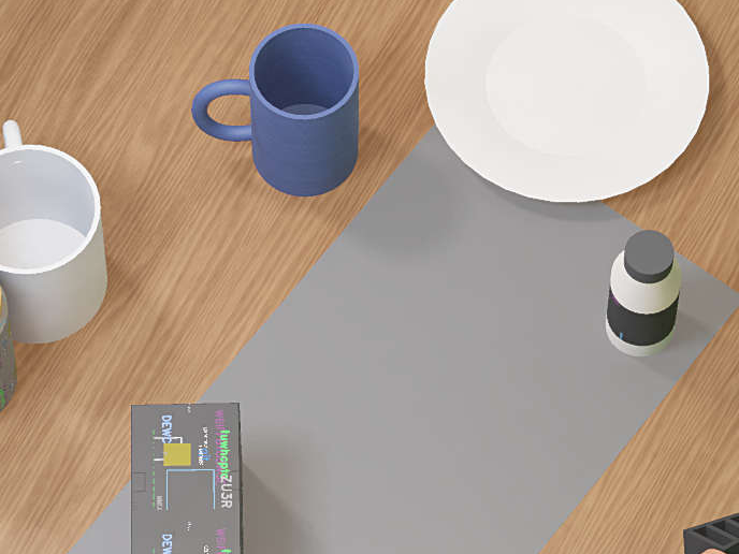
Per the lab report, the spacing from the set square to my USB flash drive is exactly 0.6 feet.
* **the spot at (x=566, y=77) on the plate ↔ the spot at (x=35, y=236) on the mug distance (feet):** 1.2
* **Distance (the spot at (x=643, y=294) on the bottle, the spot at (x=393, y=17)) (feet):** 1
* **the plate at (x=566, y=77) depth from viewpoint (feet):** 9.9
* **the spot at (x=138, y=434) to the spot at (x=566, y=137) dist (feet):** 1.2
